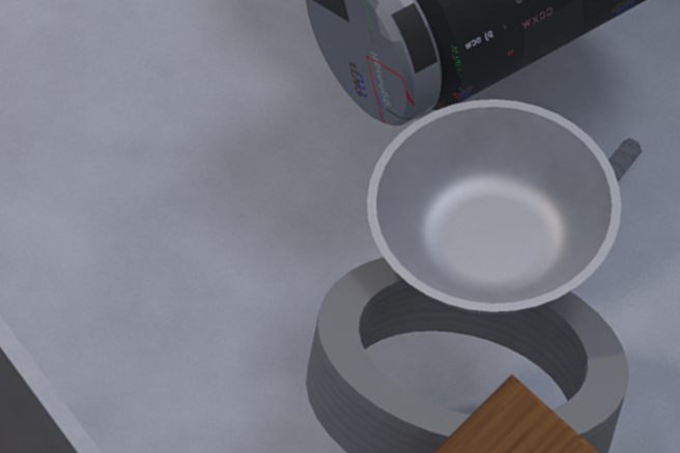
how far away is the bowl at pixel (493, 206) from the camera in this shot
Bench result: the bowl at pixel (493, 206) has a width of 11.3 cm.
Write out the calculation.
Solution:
Actual size: about 11.3 cm (from the question)
Edge pixels: (367, 206), (620, 206)
Size in pixels = 620 - 367 = 253 px
Focal length: about 2710 px
Distance from the camera = focal length * actual size / size in pixels = 2710 * 11.3 / 253 = 121.0 cm
